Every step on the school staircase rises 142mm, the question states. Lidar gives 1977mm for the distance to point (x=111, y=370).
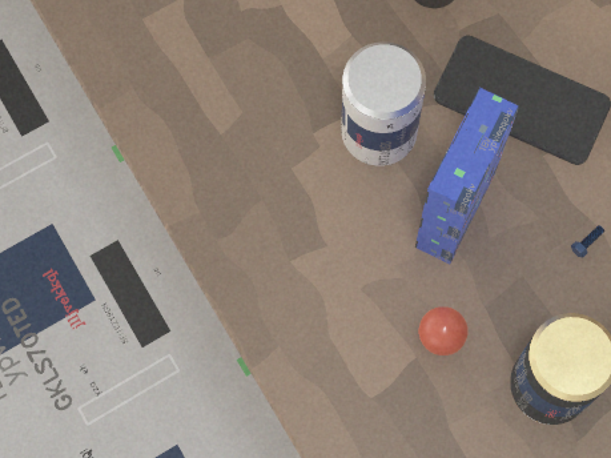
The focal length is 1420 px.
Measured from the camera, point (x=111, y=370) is 1977mm away.
